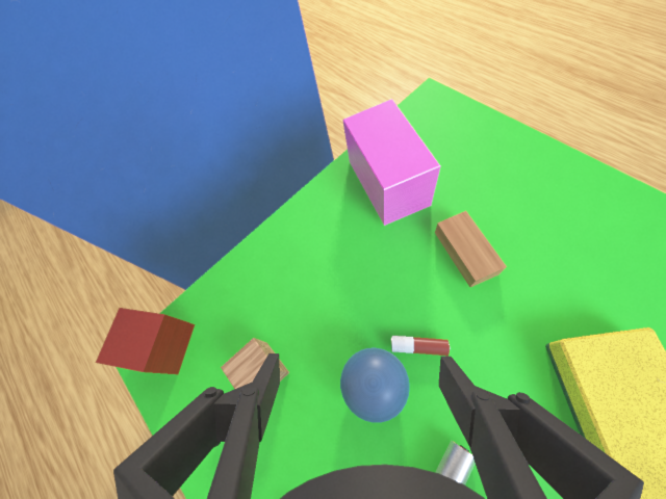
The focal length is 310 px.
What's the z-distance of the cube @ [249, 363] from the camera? Along the camera's viewing axis, the cube @ [249, 363] is 0.272 m out.
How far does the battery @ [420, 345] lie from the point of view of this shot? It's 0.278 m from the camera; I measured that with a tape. The distance from the camera to the battery @ [420, 345] is 0.278 m.
